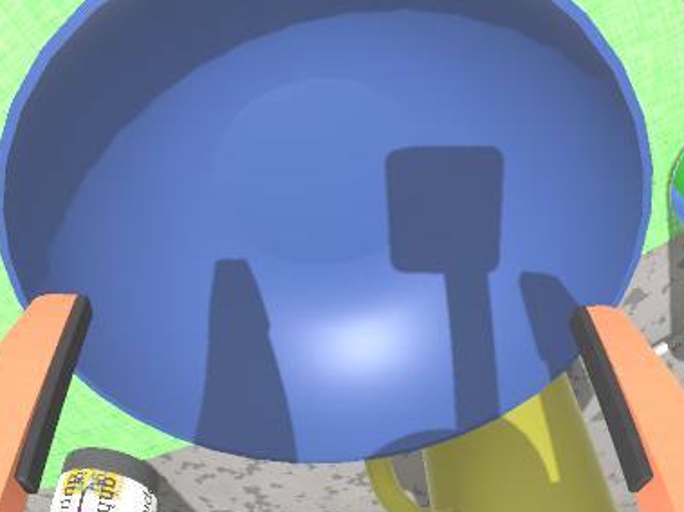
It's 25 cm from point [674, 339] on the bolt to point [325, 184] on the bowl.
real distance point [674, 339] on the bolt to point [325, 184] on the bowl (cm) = 25
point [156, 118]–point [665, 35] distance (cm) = 21.4
